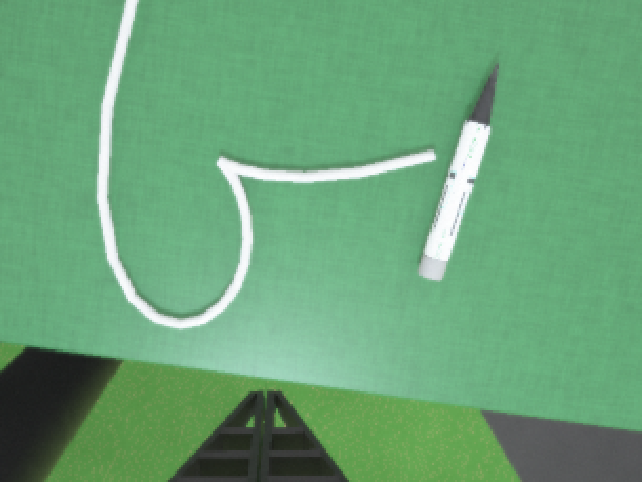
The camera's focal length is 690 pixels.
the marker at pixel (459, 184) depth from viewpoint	0.43 m
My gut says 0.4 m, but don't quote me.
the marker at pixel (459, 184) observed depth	0.43 m
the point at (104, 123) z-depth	0.42 m
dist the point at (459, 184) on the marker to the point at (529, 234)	0.06 m
